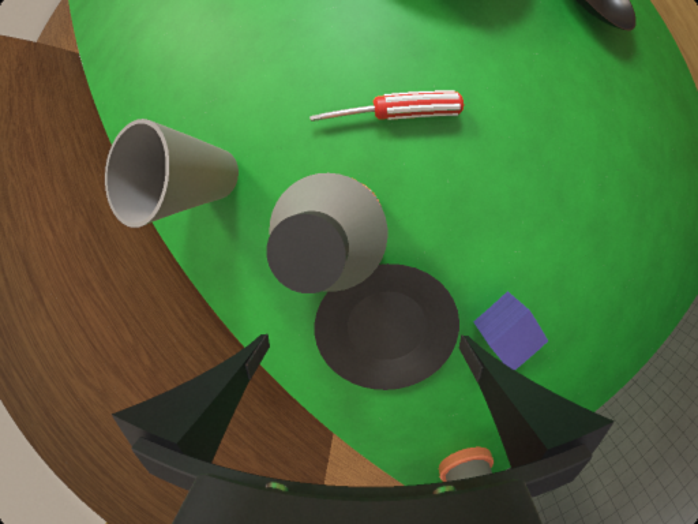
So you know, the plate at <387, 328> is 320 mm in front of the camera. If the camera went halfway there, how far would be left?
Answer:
Going by the figure you gave, it's 160 mm.
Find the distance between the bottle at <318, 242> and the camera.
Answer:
Seen from the camera, the bottle at <318, 242> lies at a depth of 115 mm.
